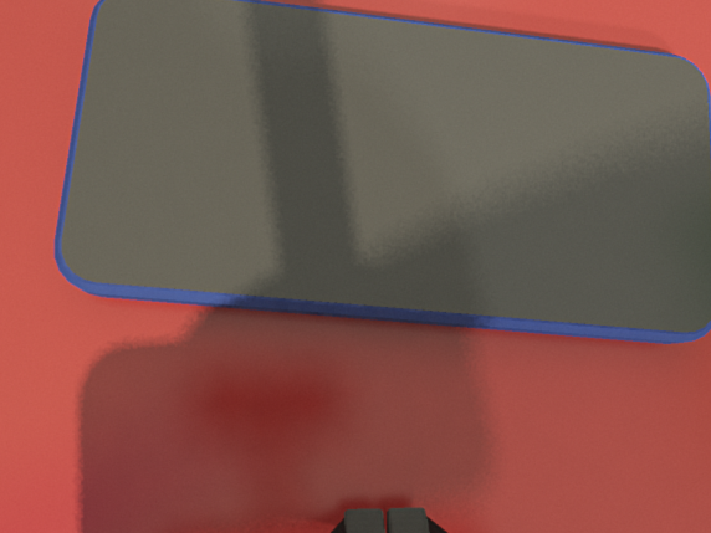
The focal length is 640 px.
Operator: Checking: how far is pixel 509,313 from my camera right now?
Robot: 13.6 cm.
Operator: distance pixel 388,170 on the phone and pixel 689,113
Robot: 7.3 cm.
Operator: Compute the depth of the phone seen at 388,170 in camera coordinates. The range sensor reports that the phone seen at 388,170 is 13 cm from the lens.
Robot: 13 cm.
